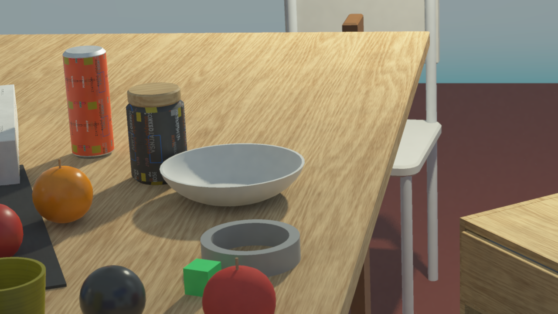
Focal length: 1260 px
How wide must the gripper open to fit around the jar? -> ~66 mm.
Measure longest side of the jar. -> ~119 mm.
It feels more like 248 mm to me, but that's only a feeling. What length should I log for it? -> ~119 mm.
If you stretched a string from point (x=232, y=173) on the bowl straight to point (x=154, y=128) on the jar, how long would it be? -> ~105 mm.
